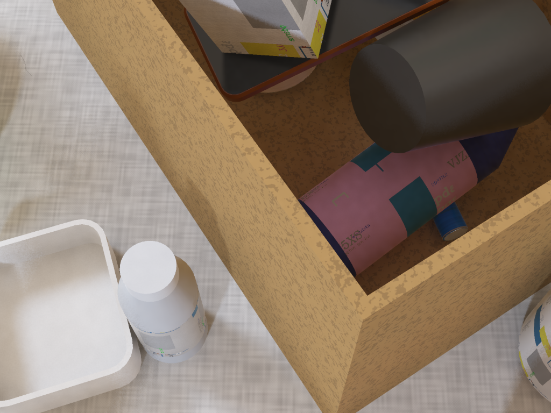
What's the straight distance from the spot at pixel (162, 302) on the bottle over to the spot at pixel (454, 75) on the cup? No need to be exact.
A string stretched from the spot at pixel (162, 302) on the bottle to the spot at pixel (454, 75) on the cup would measure 19 cm.
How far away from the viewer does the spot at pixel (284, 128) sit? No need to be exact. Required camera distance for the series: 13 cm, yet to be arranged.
The depth of the spot at pixel (284, 128) is 61 cm.
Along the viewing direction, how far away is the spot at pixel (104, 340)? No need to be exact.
The depth at the spot at pixel (104, 340) is 54 cm.
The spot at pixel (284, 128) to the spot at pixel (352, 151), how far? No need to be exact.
Measured in 3D, the distance from the spot at pixel (284, 128) to the spot at pixel (352, 151) is 5 cm.
